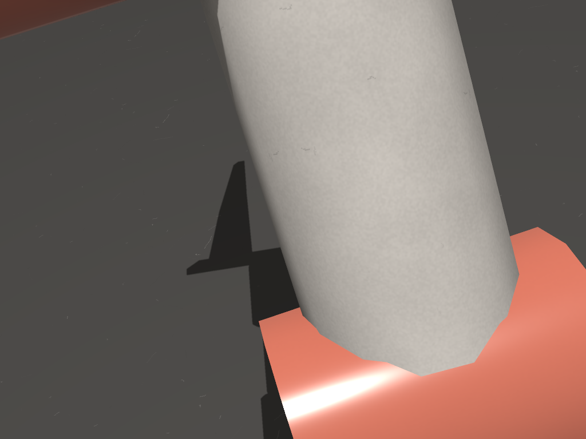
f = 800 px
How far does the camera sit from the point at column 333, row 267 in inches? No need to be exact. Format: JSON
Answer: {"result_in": 7}
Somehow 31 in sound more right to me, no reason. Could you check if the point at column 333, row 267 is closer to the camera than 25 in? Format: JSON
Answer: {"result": true}
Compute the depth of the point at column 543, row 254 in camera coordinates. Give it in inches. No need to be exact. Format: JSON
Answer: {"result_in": 7}
